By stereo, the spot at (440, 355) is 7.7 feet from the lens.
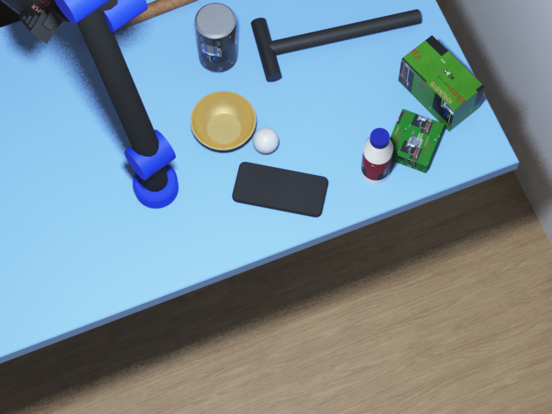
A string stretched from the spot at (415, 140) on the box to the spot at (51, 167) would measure 1.6 feet.
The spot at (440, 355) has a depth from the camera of 7.7 feet.
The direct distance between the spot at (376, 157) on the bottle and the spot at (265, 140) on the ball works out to 0.5 feet.
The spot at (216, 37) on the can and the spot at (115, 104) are 0.7 feet apart.
